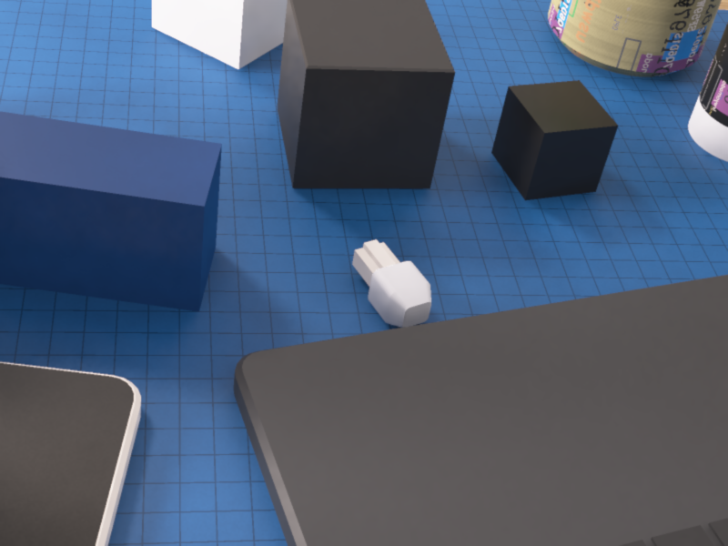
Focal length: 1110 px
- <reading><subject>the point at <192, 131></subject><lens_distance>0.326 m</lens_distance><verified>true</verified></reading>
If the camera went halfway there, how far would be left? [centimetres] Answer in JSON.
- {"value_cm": 16.3}
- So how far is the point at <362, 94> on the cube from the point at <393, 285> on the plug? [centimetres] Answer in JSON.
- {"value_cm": 5.6}
